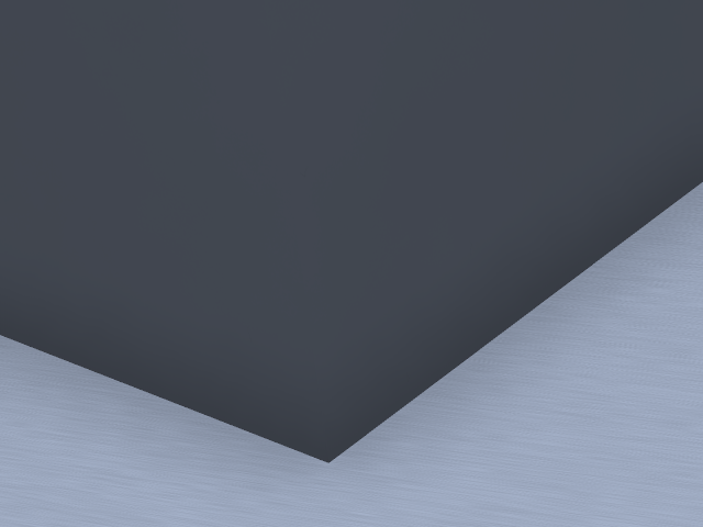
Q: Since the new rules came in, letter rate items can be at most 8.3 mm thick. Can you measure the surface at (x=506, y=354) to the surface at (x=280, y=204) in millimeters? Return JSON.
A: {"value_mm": 116}
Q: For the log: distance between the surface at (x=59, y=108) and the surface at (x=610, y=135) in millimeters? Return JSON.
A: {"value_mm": 190}
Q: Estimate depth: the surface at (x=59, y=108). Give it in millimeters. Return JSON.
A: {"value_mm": 551}
